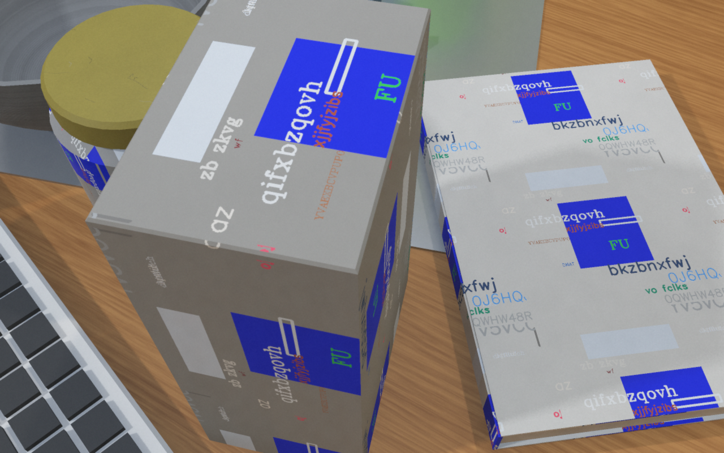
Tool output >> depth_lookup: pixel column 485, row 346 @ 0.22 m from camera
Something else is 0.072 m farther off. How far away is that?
It works out to 0.292 m.
